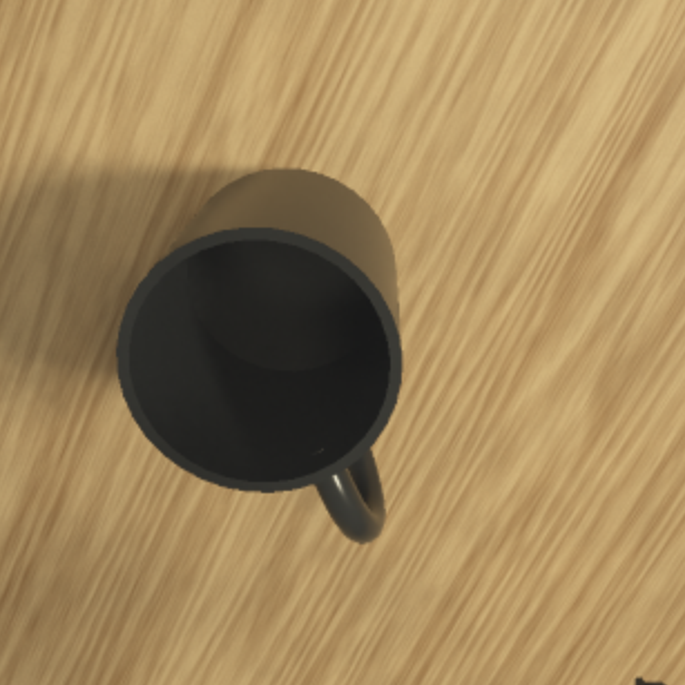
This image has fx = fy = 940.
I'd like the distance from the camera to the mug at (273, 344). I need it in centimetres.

30.7 cm.

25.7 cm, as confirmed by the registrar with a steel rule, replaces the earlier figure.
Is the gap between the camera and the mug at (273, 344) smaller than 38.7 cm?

Yes.

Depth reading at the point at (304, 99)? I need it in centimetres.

23.7 cm.

